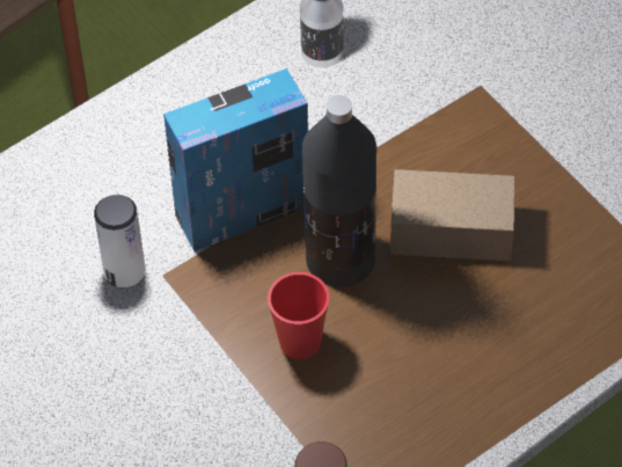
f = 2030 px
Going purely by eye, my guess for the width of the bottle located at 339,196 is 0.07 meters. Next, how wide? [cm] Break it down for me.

Depth ≈ 242.0 cm
Opposite edges: (304, 191), (375, 191)
Size in the image = 375 - 304 = 71 px
True size = depth * size in the image / focal length = 242.0 * 71 / 2030 = 8.5 cm
